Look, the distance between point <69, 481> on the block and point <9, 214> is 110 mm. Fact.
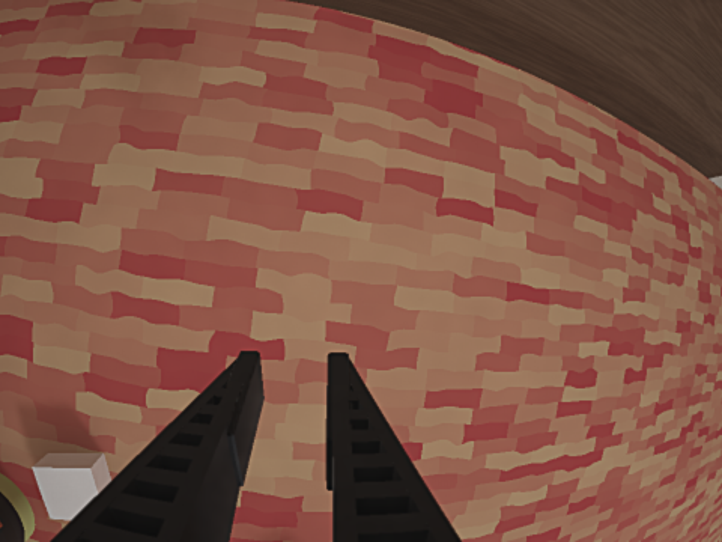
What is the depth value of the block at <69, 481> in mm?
around 104 mm
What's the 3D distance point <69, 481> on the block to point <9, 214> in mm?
110 mm
